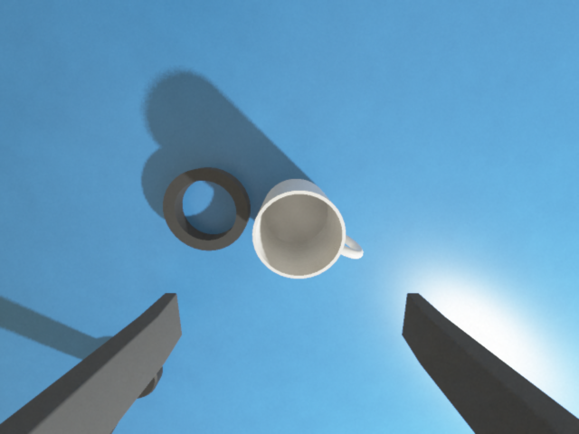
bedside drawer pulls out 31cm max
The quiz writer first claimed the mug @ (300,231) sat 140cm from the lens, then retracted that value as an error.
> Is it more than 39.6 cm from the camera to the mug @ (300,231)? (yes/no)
no
